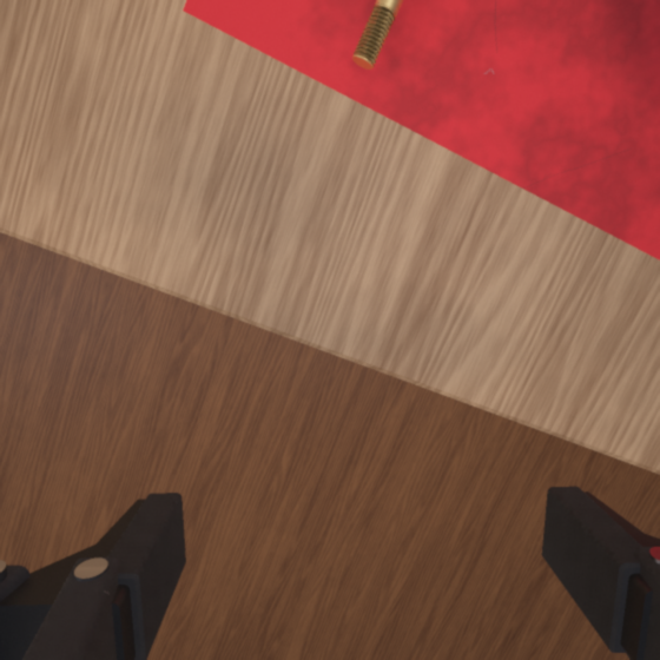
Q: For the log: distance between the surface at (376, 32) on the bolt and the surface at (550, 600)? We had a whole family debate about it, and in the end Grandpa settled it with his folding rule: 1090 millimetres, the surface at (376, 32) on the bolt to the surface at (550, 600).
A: 1090 millimetres.
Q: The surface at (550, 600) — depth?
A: 933 millimetres.
